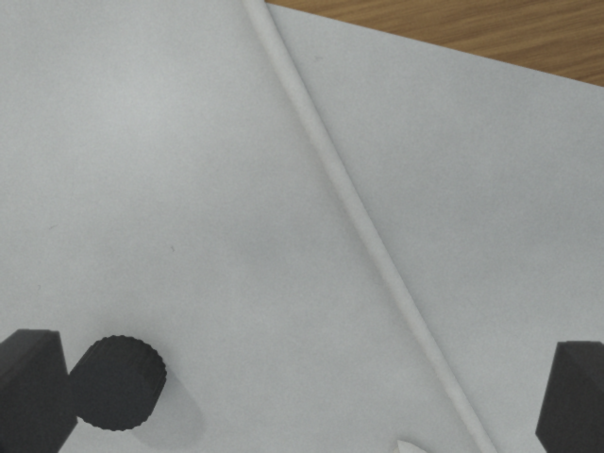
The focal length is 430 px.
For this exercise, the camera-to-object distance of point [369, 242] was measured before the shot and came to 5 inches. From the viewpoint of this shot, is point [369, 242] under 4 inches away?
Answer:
No
